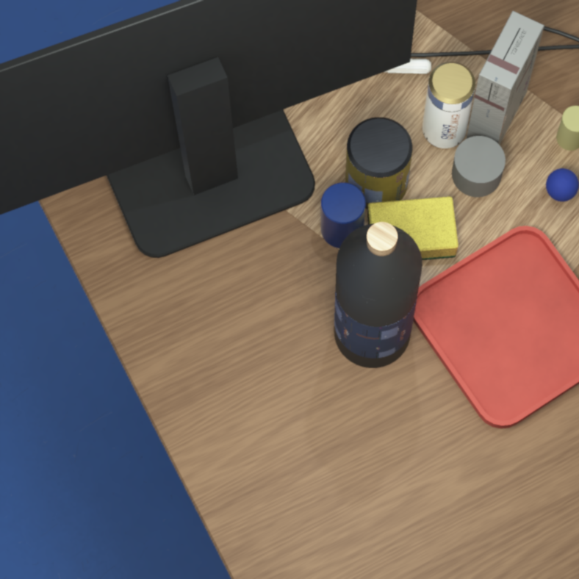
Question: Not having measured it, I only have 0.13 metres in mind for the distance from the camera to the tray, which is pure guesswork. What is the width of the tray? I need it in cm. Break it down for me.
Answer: Depth ≈ 203.0 cm
Edges: (448, 370), (578, 280)
Size in pixels = sqrt((578 - 448)^2 + (370 - 280)^2) = 158 px
Focal length ≈ 1760 px
Actual size = depth * size in pixels / focal length = 203.0 * 158 / 1760 = 18.2 cm
